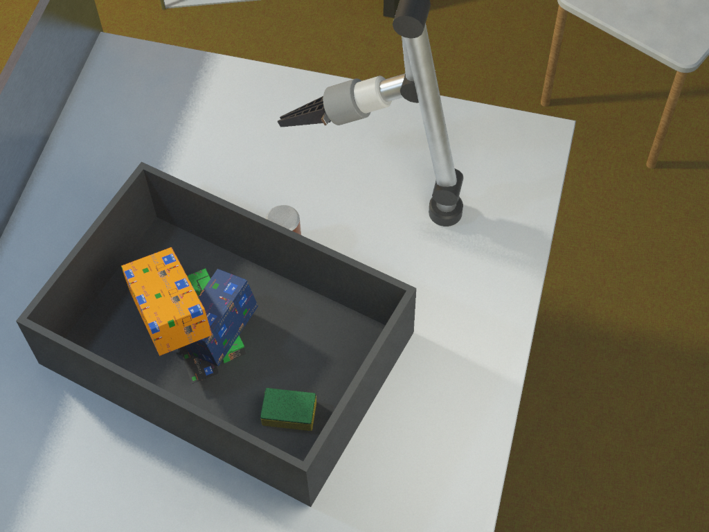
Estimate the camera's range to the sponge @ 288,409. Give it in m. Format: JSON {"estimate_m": 2.16}
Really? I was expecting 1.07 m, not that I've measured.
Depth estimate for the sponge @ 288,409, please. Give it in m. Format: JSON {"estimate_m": 2.16}
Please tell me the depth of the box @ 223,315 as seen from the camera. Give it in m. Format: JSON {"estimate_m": 2.17}
